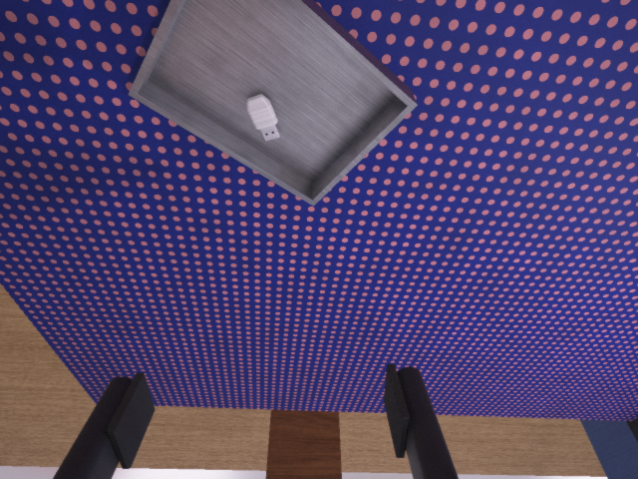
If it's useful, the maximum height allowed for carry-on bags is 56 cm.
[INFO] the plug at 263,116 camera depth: 29 cm
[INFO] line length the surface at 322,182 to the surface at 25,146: 25 cm
